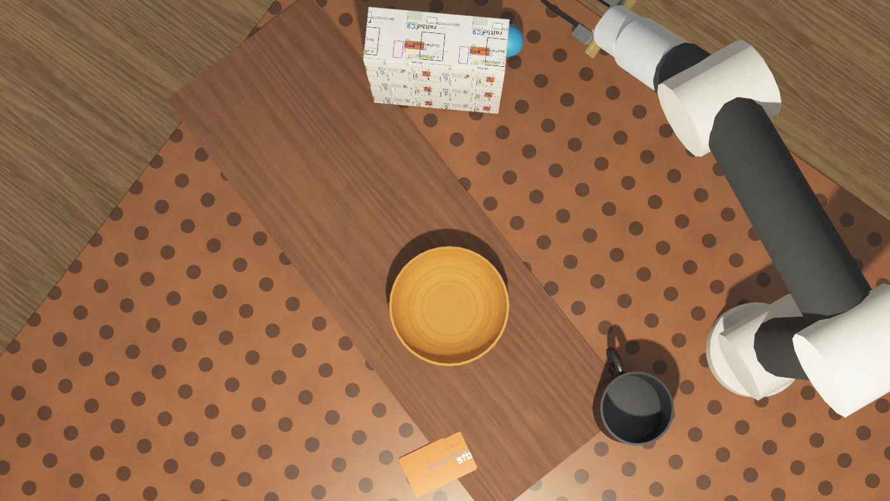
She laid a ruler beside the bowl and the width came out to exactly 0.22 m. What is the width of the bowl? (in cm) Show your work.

Real size: about 22.0 cm, as given
Answer: 22.0 cm
